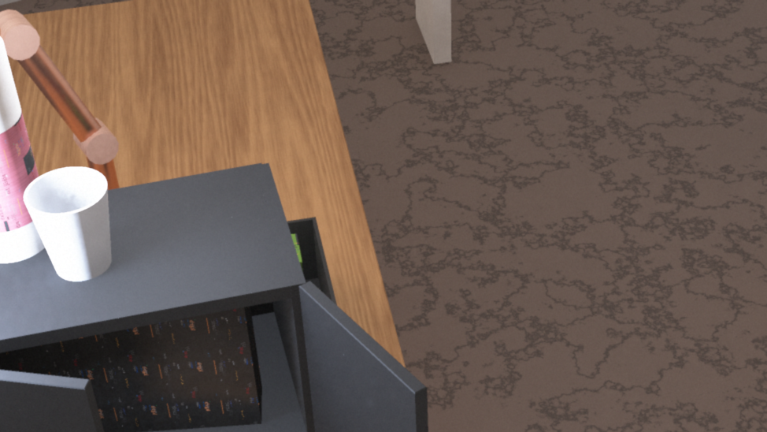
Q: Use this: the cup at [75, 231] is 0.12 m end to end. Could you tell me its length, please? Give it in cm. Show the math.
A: Physical size = 12.0 cm (as stated)
There's nothing to calculate: the length is 12.0 cm.
